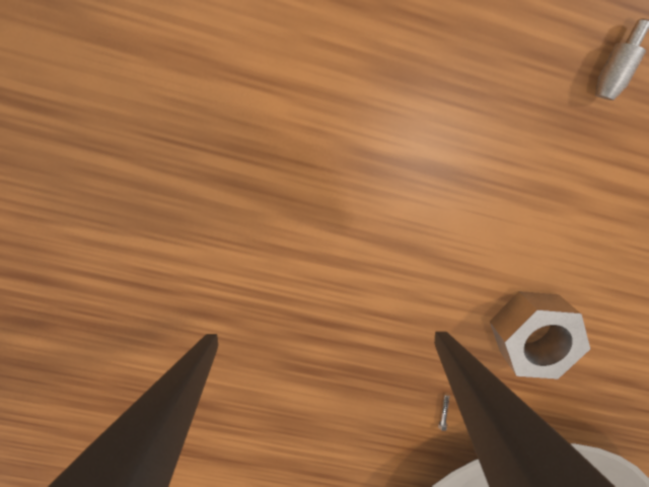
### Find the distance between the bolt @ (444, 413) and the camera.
25cm or so.

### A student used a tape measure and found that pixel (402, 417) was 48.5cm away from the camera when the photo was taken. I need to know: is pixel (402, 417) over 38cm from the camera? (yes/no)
yes

